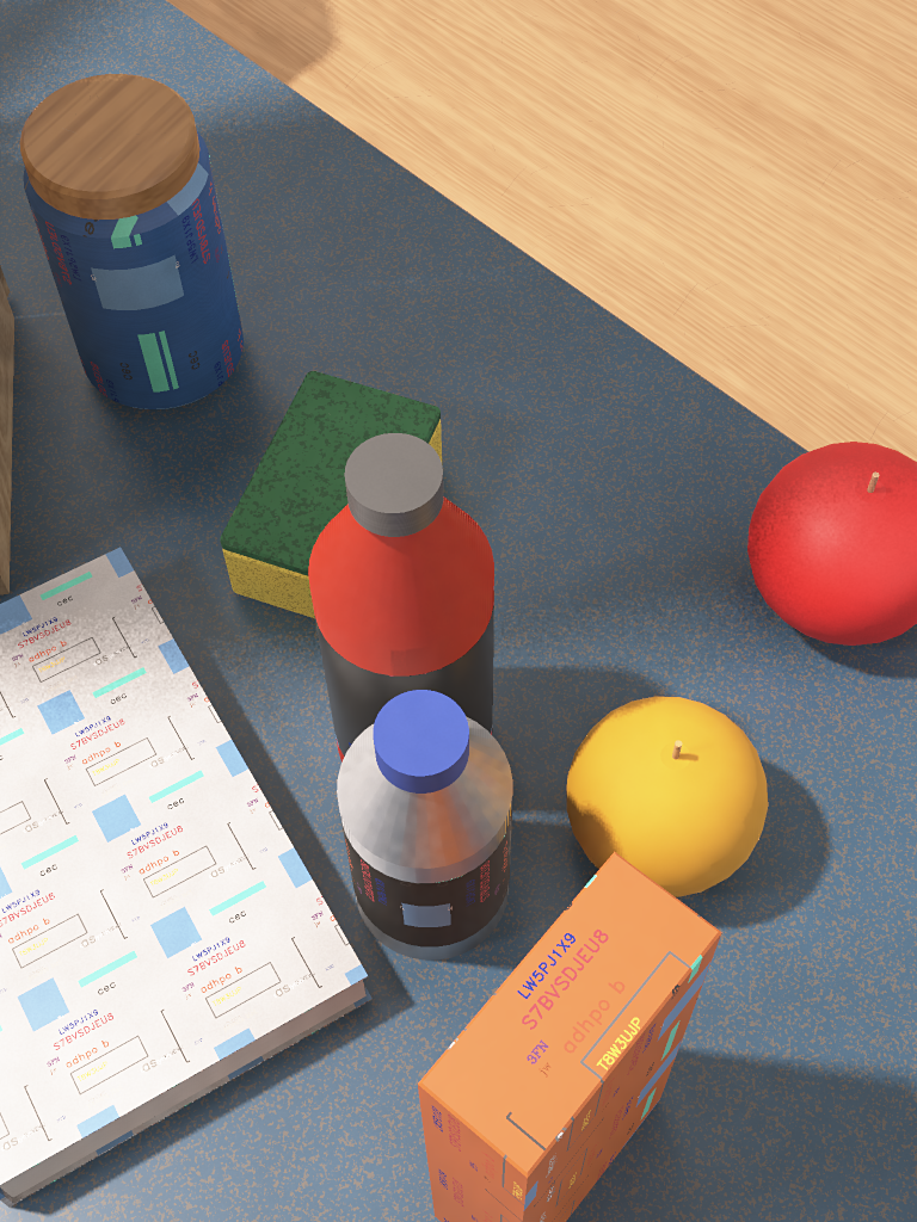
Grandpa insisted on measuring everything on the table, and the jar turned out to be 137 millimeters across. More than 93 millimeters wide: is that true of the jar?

Yes

